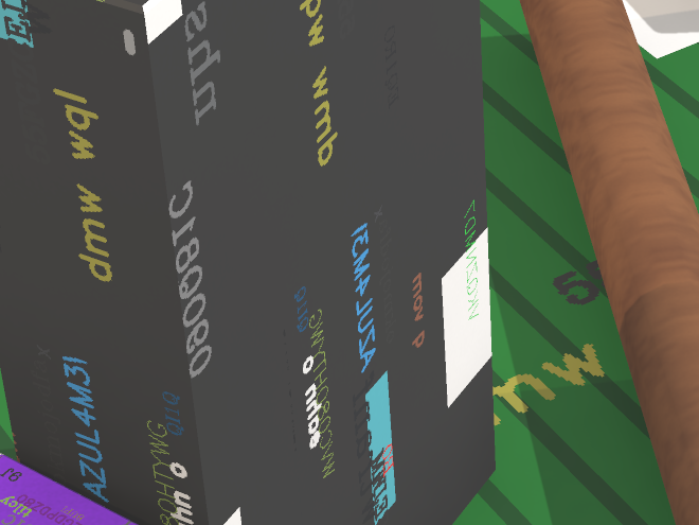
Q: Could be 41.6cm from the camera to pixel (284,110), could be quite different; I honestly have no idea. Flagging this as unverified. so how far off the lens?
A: 41.5cm
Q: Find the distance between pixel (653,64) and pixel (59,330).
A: 26.4cm
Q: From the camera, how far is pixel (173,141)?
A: 38.9cm
